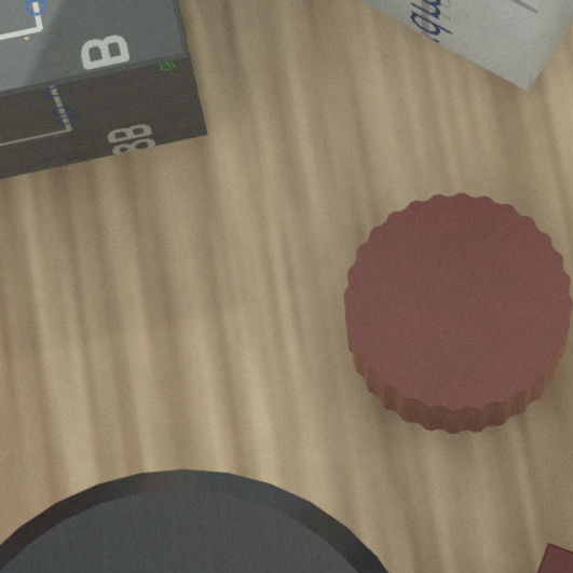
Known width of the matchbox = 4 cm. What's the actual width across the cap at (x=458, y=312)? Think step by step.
Depth ≈ 40.6 cm
Endpoints: (345, 319), (572, 307)
Size in the image = √((572 - 345)² + (319 - 307)²) = 227 px
Focal length ≈ 2090 px
Actual size = depth × size in the image / focal length = 40.6 × 227 / 2090 = 4.4 cm
